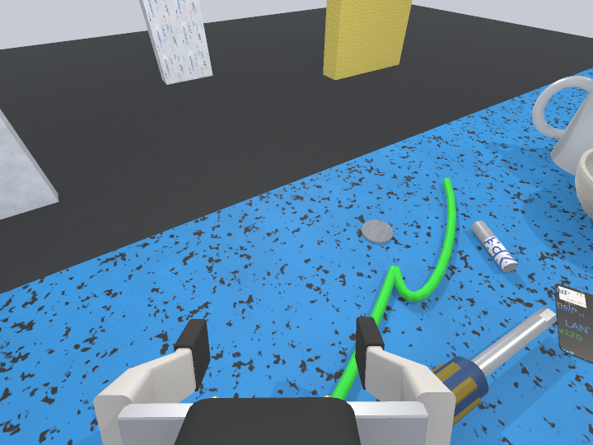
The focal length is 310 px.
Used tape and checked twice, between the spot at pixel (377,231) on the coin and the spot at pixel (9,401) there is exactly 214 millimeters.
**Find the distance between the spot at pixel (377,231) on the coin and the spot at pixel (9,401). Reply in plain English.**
The stated value is 214 millimeters.

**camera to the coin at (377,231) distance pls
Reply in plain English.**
214 millimeters from the camera.

